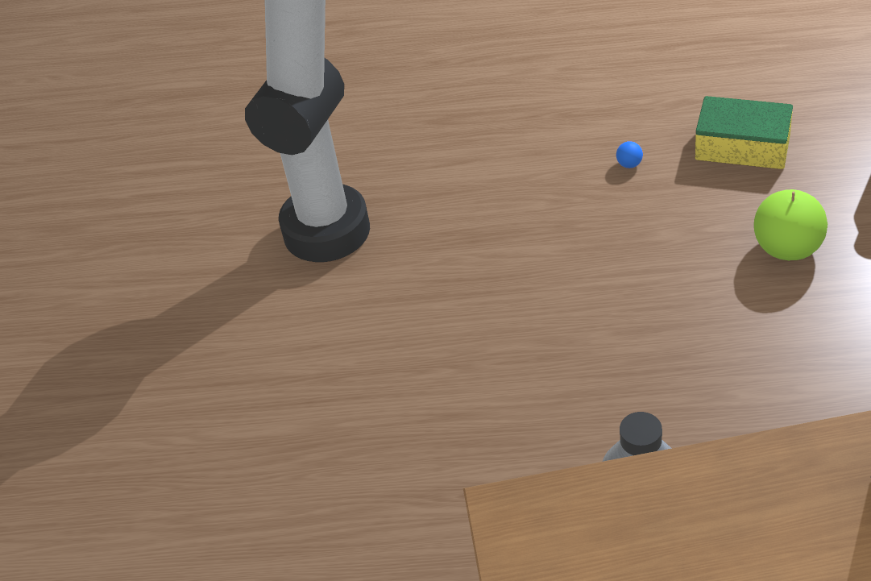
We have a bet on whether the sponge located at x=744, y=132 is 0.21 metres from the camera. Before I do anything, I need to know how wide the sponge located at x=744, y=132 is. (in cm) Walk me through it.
Distance ≈ 133.4 cm
Edges: (697, 127), (789, 136)
Apparent size = √((789 − 697)² + (136 − 127)²) = 92 px
Focal length ≈ 1310 px
True size = distance × apparent size ÷ focal length = 133.4 × 92 ÷ 1310 = 9.4 cm
